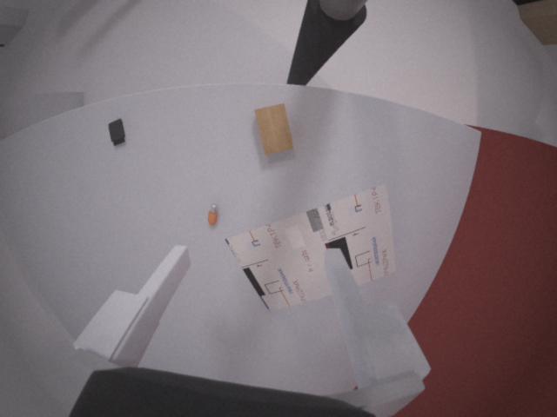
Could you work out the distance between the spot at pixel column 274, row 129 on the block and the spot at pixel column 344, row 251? 253 mm.
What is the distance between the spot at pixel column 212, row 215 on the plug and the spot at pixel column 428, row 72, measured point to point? 1406 mm.
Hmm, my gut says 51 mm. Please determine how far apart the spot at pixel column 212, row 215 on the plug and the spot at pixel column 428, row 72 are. 1406 mm.
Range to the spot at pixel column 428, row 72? 893 mm.
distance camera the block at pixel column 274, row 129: 280 mm.
